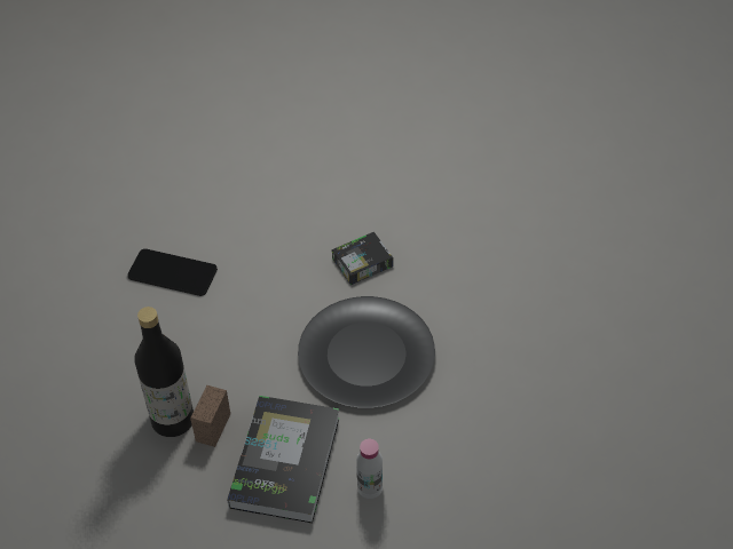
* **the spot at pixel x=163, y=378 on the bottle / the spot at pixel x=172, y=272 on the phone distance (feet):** 1.3
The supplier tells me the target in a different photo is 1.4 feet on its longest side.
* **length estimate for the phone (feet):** 0.5
